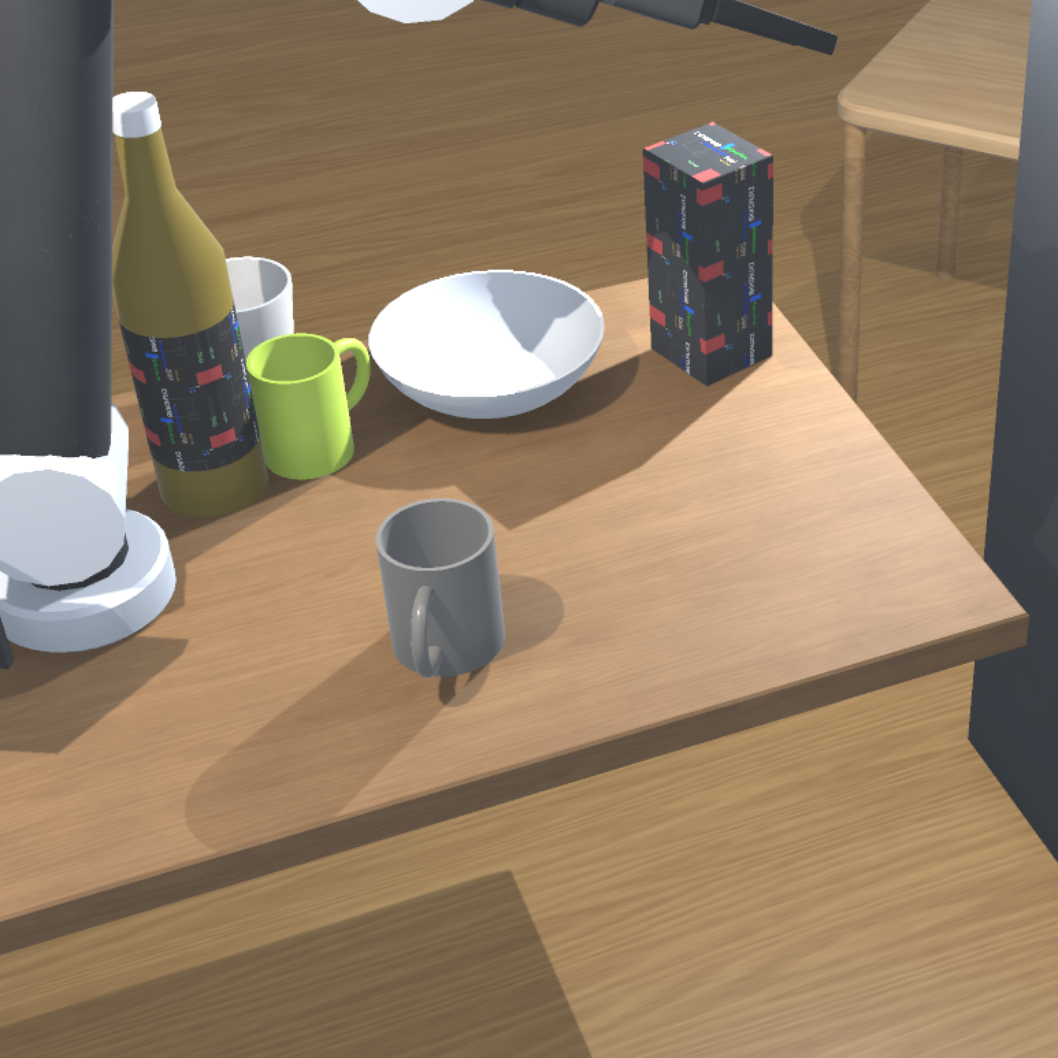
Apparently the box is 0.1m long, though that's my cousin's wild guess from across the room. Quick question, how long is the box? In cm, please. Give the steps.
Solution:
Depth ≈ 149.5 cm
Endpoints: (706, 125), (717, 381)
Span in pixels = √((717 − 706)² + (381 − 125)²) = 256 px
Focal length ≈ 1970 px
True span = depth × span in pixels / focal length = 149.5 × 256 / 1970 = 19.4 cm
